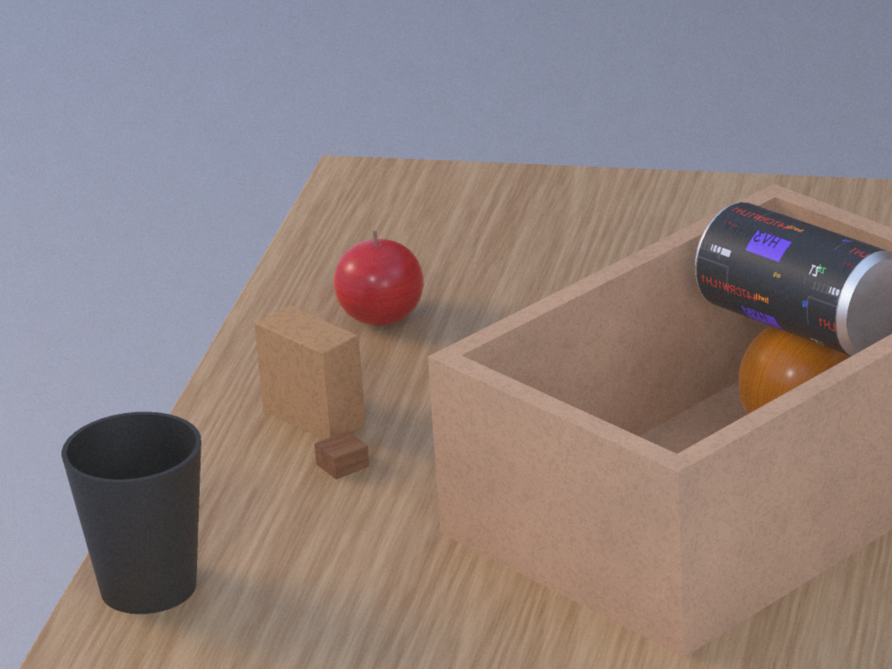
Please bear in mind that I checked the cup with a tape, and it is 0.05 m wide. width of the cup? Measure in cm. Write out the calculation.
Actual span ≈ 5.0 cm (as stated)
There's nothing to calculate: the width is 5.0 cm.
